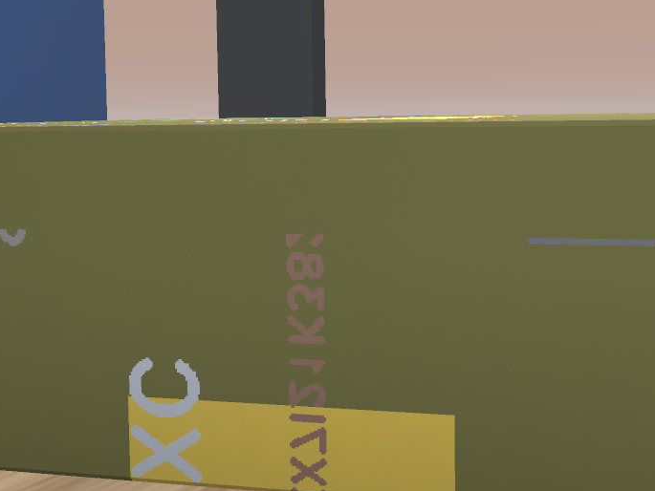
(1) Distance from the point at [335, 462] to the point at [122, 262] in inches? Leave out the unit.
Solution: 1.9
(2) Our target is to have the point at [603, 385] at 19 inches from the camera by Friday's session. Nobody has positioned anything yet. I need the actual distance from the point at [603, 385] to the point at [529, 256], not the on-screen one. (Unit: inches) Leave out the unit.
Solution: 0.9
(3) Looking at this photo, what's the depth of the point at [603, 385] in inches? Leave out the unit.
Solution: 9
